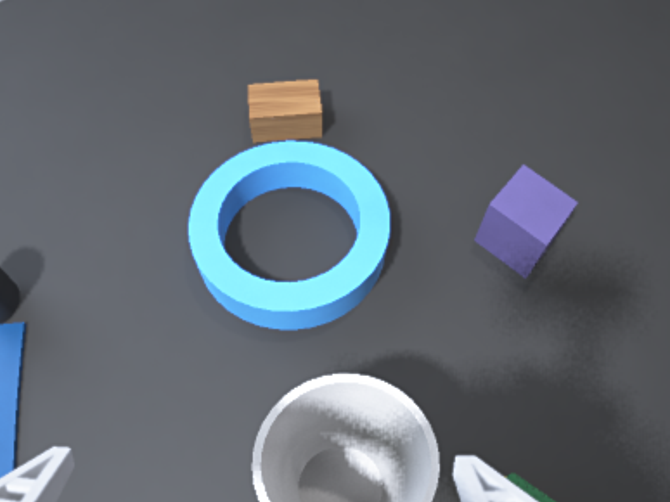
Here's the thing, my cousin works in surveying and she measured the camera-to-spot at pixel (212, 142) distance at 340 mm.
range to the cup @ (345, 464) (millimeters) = 245
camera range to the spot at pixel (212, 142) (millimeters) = 340
